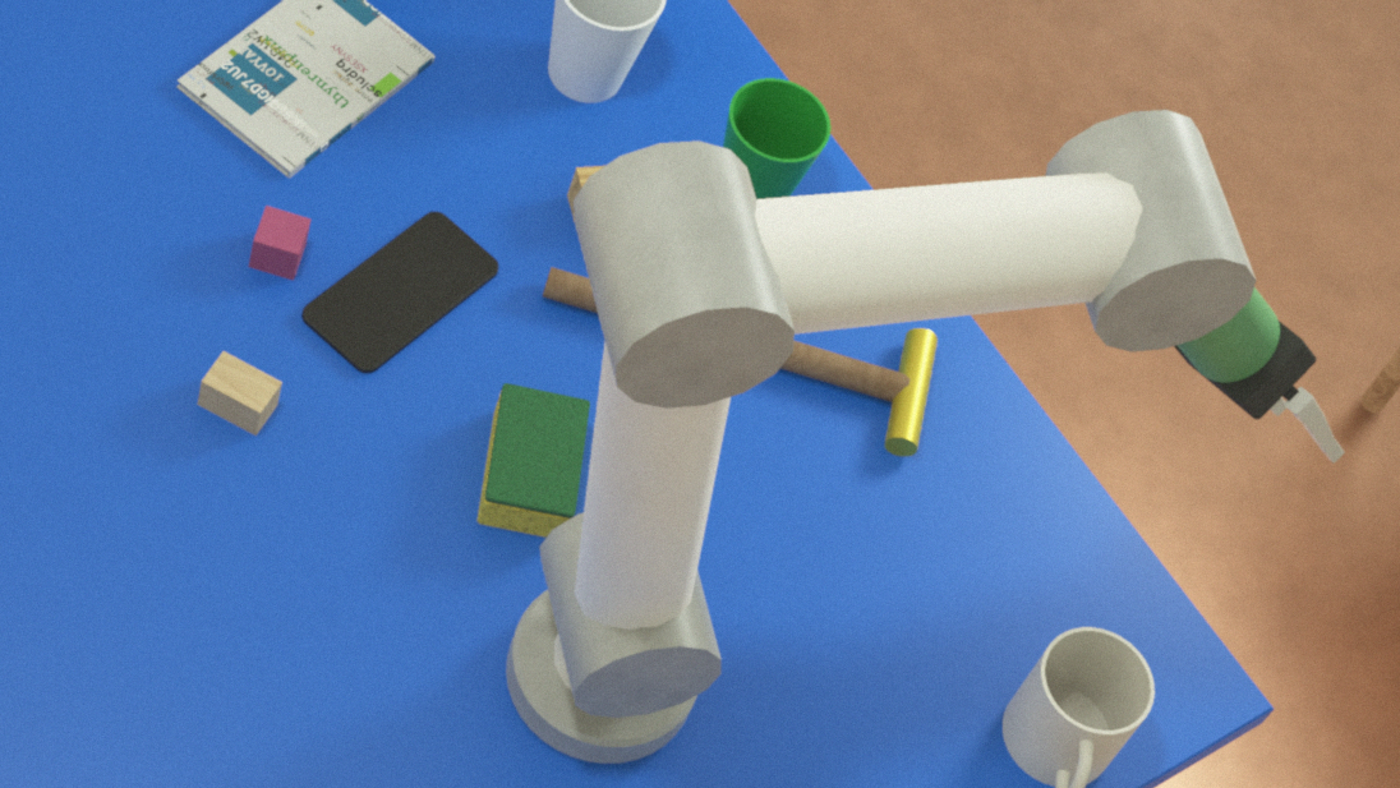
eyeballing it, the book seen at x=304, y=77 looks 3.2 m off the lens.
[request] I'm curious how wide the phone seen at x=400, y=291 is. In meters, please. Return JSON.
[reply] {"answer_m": 0.08}
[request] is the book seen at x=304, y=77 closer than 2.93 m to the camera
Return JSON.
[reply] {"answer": true}
